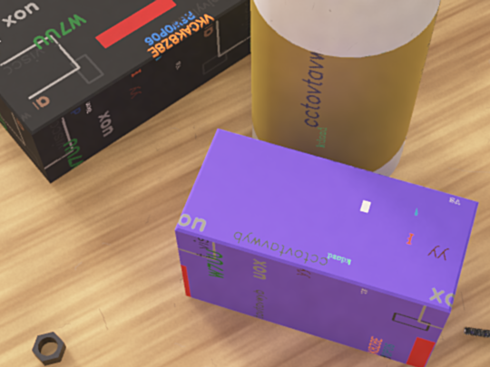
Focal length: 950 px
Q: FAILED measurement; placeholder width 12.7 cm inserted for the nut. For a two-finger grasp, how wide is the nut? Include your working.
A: Depth ≈ 32.2 cm
Edges: (37, 337), (60, 360)
Size in the image = sqrt((60 - 37)^2 + (360 - 337)^2) = 33 px
True size = depth * size in the image / focal length = 32.2 * 33 / 950 = 1.1 cm
